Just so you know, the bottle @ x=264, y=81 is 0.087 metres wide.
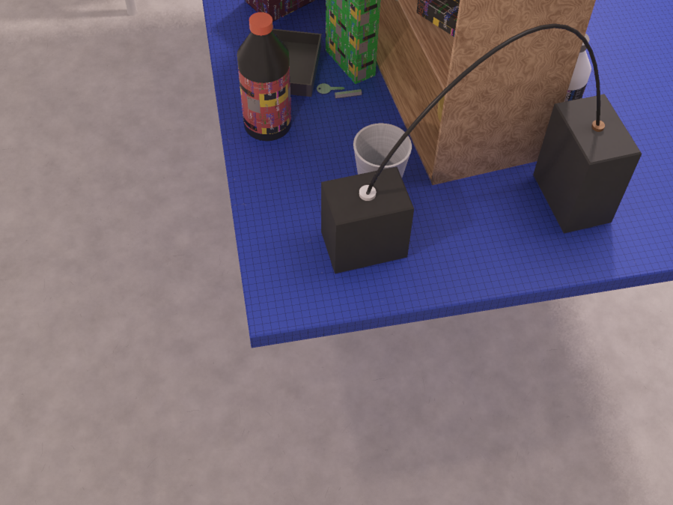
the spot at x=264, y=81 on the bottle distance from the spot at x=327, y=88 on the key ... 0.231 metres
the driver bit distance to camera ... 1.742 metres
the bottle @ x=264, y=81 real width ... 0.087 metres
